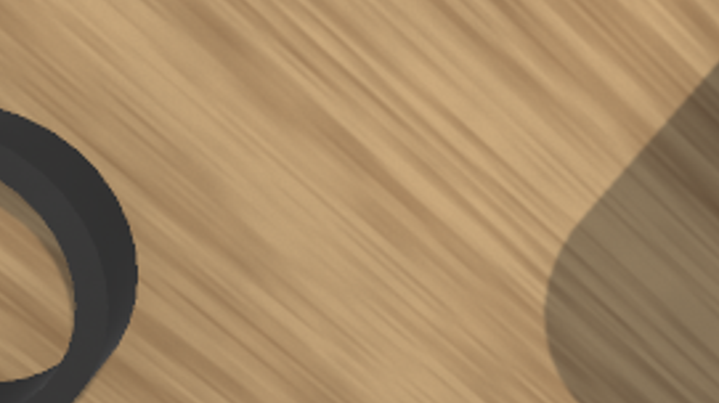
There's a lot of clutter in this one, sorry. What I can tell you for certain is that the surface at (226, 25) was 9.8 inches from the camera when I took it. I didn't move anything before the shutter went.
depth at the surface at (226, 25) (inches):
9.8
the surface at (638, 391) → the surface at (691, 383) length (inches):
0.6
